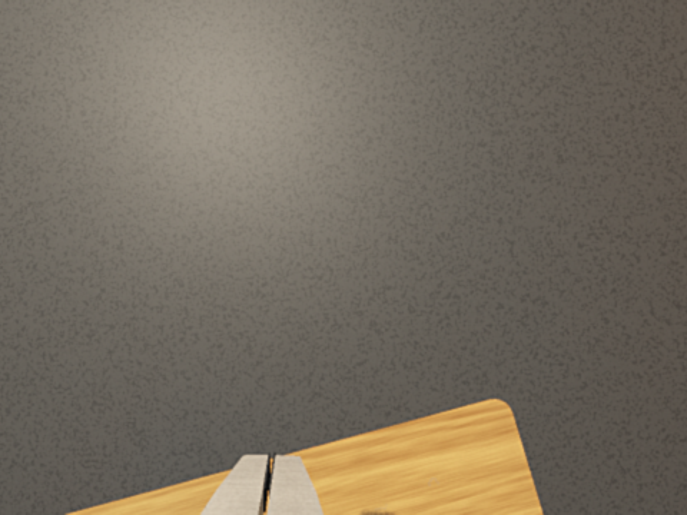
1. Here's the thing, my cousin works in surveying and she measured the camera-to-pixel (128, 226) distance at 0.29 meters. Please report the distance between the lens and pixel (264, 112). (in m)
0.29 meters
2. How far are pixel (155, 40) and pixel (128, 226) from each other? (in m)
0.11 meters
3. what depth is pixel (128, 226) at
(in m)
0.29 meters
